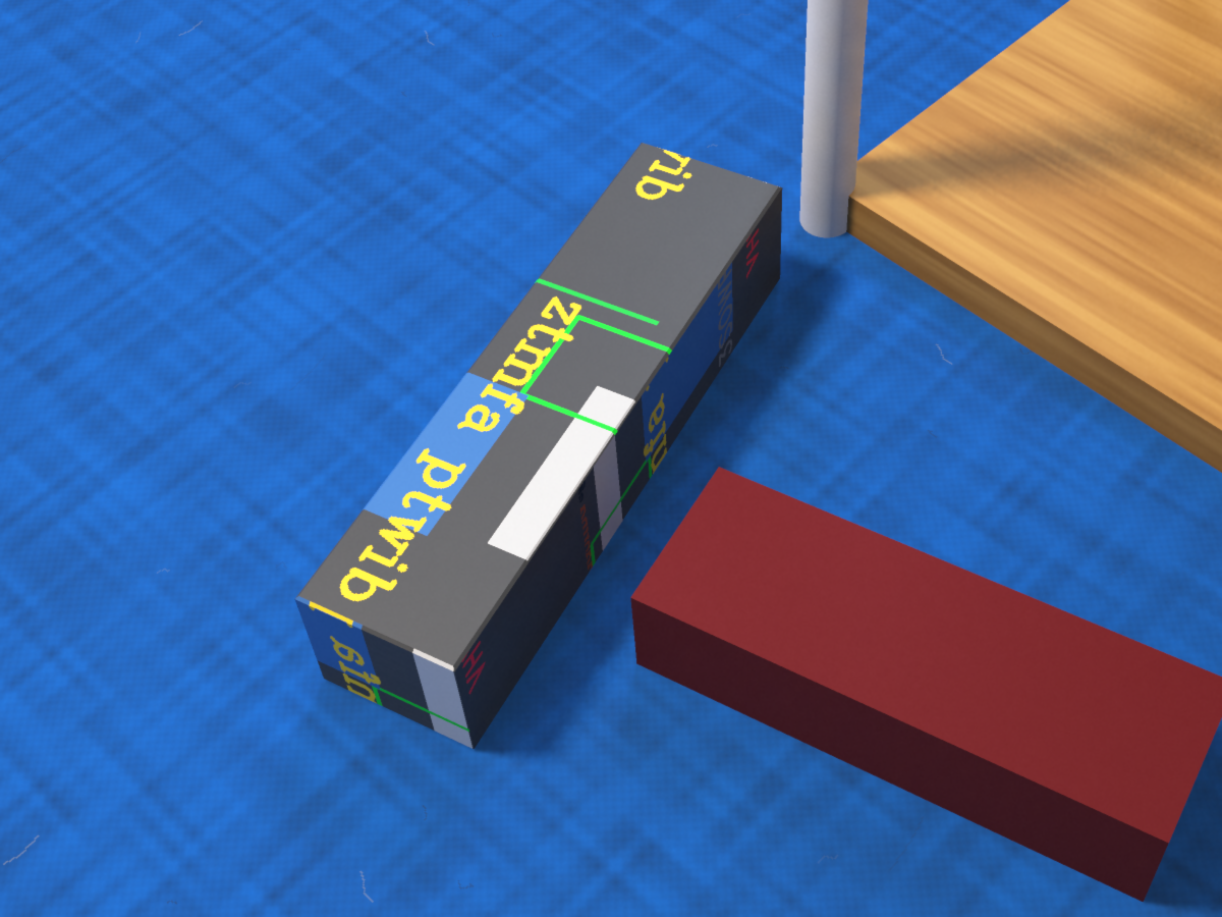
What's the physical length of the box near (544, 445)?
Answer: 7.1 inches
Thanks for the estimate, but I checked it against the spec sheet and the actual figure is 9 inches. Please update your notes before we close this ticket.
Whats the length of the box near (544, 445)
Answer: 9 inches
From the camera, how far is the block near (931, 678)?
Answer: 20.1 inches
